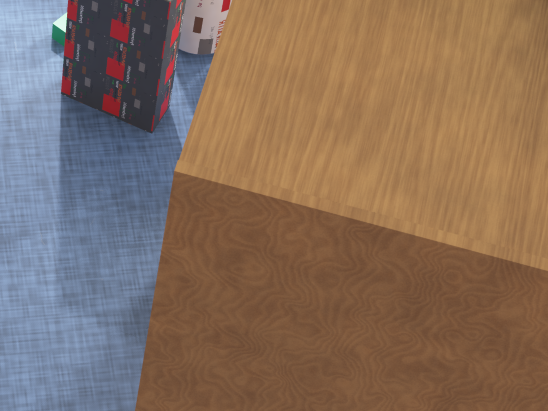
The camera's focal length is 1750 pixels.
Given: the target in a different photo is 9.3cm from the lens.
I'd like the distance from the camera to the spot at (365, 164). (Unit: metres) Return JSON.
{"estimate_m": 1.045}
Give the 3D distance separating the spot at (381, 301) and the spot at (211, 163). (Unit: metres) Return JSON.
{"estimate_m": 0.14}
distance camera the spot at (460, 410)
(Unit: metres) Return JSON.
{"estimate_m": 1.149}
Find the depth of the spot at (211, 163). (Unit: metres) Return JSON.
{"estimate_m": 1.029}
